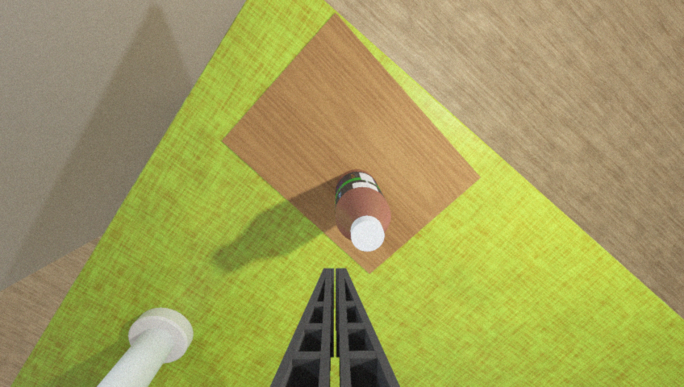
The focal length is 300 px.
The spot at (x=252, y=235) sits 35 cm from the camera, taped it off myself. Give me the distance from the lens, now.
35 cm.
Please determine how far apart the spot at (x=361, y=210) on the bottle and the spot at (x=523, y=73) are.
Roughly 88.9 cm.
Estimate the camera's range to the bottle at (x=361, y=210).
Roughly 23.1 cm.
